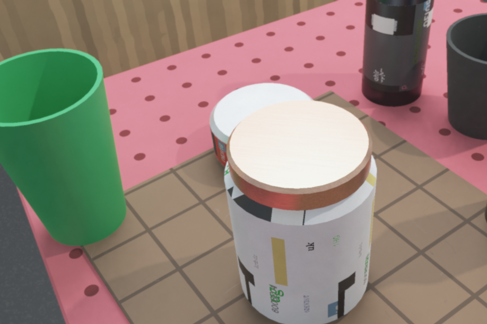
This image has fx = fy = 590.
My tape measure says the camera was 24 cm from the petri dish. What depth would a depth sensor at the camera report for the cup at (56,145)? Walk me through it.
Actual size: about 7.2 cm
Endpoints: (11, 177), (109, 110)
Size in the image = sqrt((109 - 11)^2 + (177 - 110)^2) = 119 px
Depth = focal length * actual size / size in the image = 590 * 7.2 / 119 = 35.7 cm
